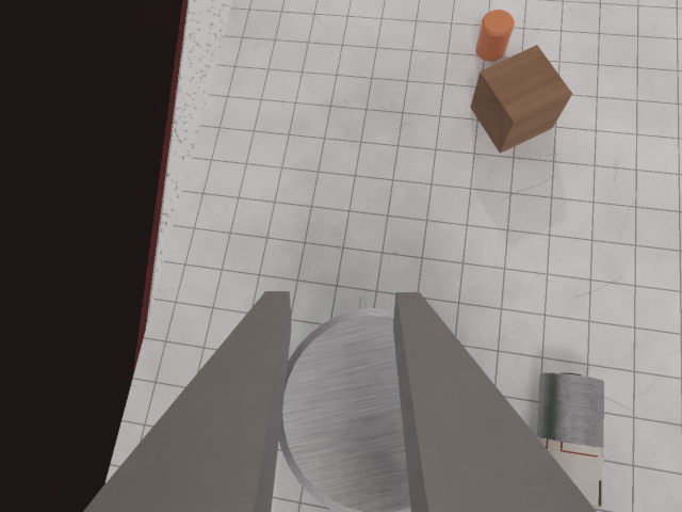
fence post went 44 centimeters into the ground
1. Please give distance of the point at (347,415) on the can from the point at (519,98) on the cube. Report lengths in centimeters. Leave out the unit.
16.7
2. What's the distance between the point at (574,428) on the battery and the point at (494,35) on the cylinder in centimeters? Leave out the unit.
19.5
